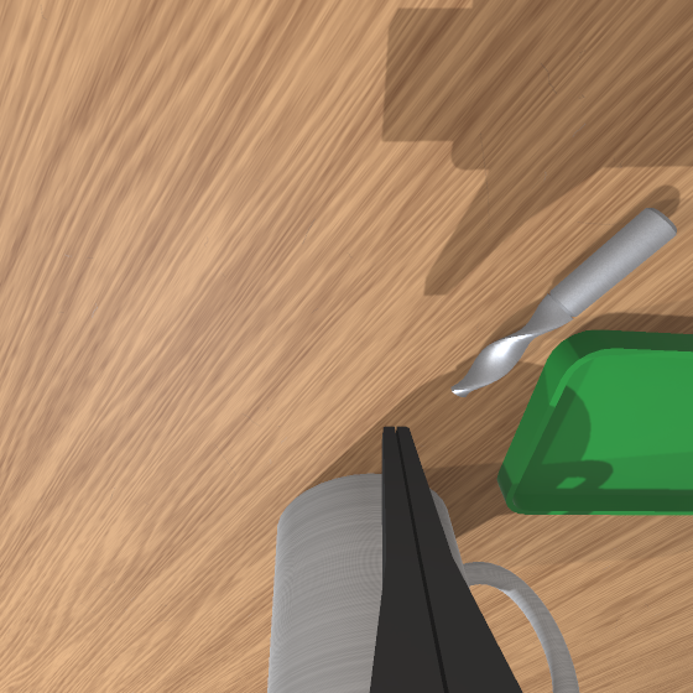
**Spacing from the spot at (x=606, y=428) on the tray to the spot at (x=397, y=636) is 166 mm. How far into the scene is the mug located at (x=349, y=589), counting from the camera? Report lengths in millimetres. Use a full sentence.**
Measured from the camera, the mug located at (x=349, y=589) is 179 mm away.

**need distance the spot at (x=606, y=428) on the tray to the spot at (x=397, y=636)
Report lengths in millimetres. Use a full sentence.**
Taking depth into account, the spot at (x=606, y=428) on the tray and the spot at (x=397, y=636) are 166 mm apart.

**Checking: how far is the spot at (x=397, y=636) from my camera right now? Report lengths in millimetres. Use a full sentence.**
The spot at (x=397, y=636) sits 88 mm from the camera.

